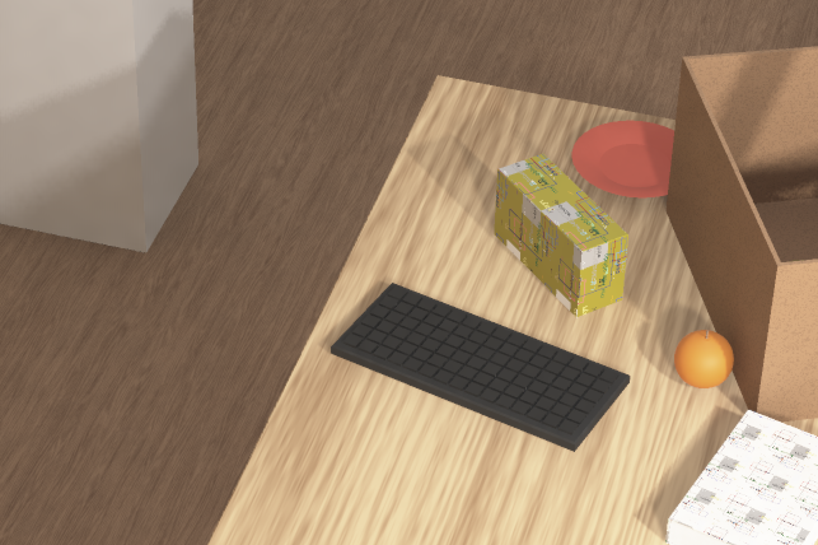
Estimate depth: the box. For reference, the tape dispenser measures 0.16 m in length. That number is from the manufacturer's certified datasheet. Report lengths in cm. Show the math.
Physical size ≈ 20.1 cm
Opposite edges: (497, 171), (622, 296)
Size in the image = √((622 − 497)² + (296 − 171)²) = 177 px
Focal length ≈ 2590 px
Distance = focal length × physical size ÷ size in the image = 2590 × 20.1 ÷ 177 = 294.1 cm
